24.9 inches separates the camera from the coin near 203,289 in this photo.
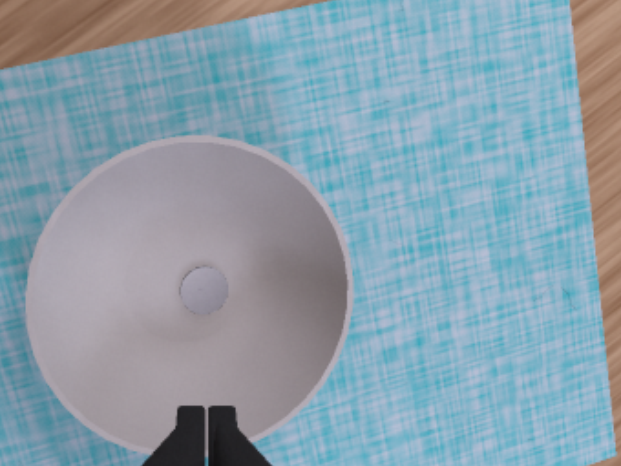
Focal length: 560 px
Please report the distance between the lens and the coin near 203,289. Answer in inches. The depth is 24.9 inches.
